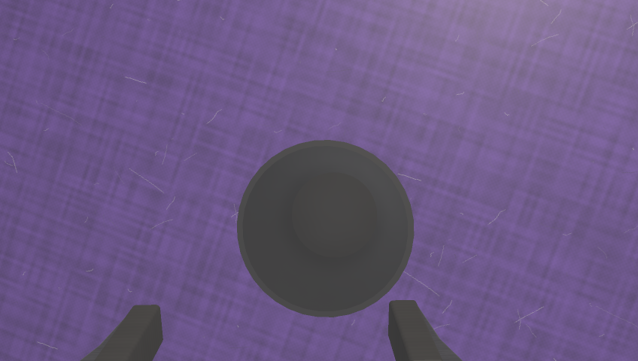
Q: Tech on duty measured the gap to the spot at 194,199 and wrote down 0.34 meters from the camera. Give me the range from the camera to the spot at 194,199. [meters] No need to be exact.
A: 0.34
